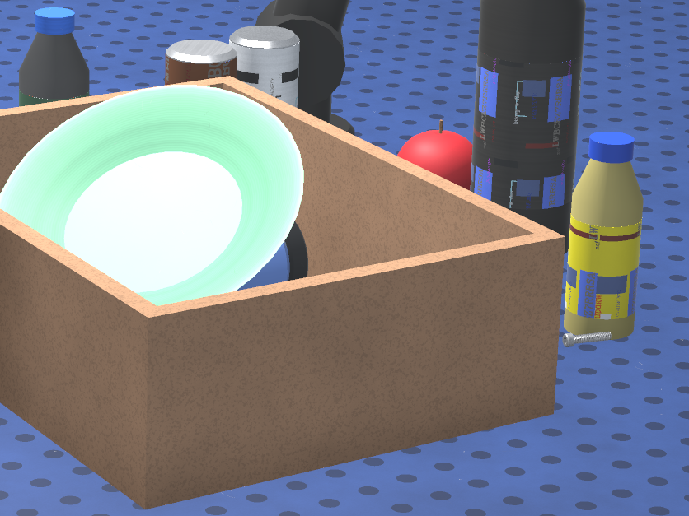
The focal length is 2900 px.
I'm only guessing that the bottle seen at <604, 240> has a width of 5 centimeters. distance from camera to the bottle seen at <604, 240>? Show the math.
True size ≈ 4.8 cm
Endpoints: (569, 232), (641, 237)
Size in pixels = √((641 − 569)² + (237 − 232)²) = 72 px
Distance from the camera = focal length × true size / size in pixels = 2900 × 4.8 / 72 = 193.3 cm
